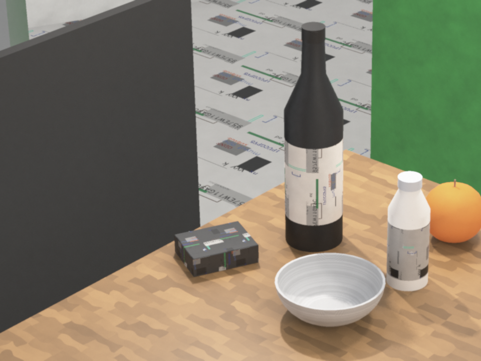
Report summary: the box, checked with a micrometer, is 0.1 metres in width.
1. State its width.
0.1 metres
